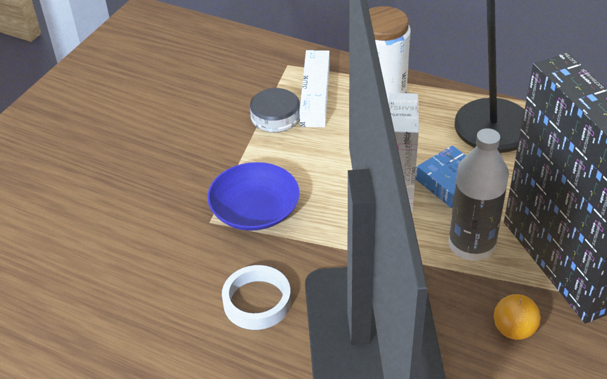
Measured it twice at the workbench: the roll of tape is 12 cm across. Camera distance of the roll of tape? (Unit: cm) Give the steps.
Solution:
True size = 12.0 cm (from the question)
Opposite edges: (223, 302), (290, 292)
Size in the image = √((290 - 223)² + (302 - 292)²) = 68 px
Focal length ≈ 880 px
Depth = focal length · true size / size in the image = 880 · 12.0 / 68 = 155.3 cm
